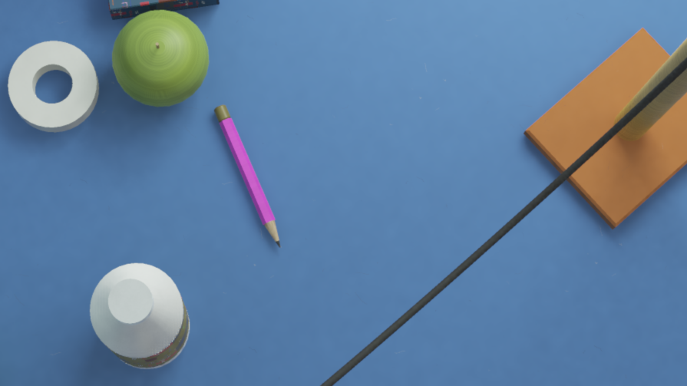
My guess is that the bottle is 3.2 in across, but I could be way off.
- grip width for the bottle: 2.5 in
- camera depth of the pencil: 54.8 in
